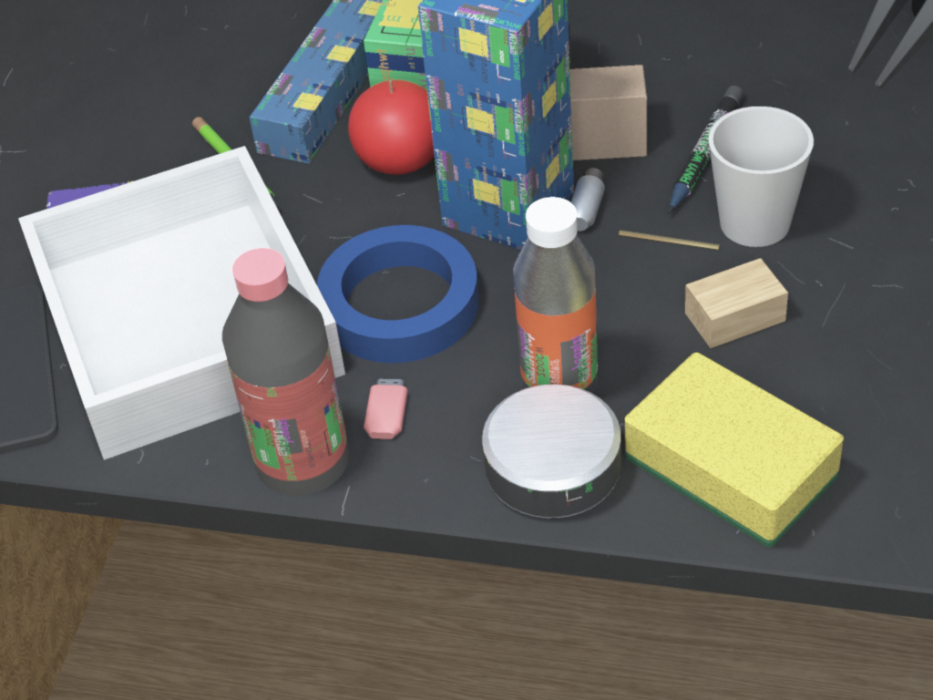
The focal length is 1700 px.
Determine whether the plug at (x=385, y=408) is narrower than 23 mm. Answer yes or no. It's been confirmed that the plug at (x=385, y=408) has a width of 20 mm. Yes
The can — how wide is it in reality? 68 mm
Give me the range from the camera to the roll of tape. 917 mm
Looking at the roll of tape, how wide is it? 85 mm
